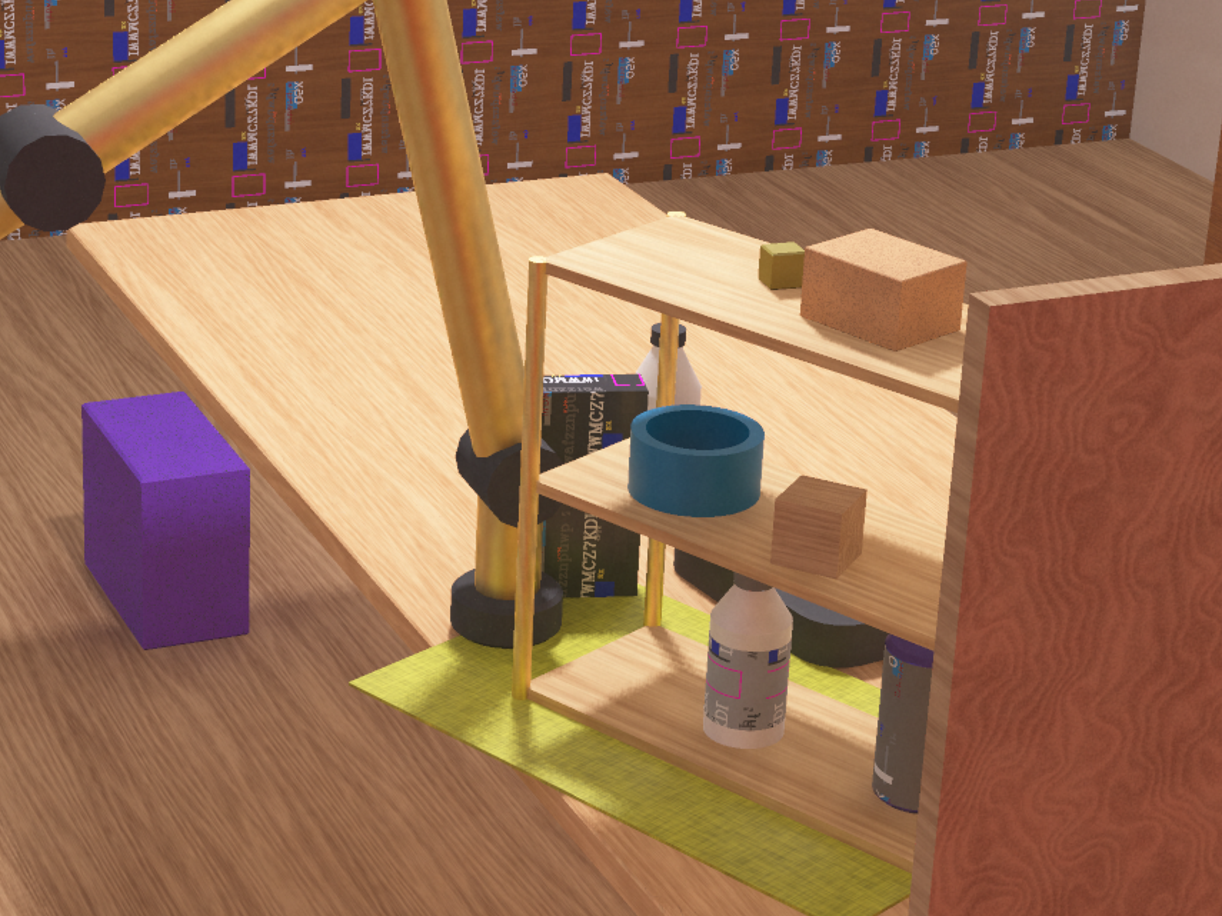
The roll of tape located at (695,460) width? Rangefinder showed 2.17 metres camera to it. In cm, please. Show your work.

Depth: about 217.0 cm (given)
Endpoints: (629, 457), (760, 464)
Size in pixels = sqrt((760 - 629)^2 + (464 - 457)^2) = 131 px
Focal length: about 3010 px
Physical size = depth * size in pixels / focal length = 217.0 * 131 / 3010 = 9.4 cm
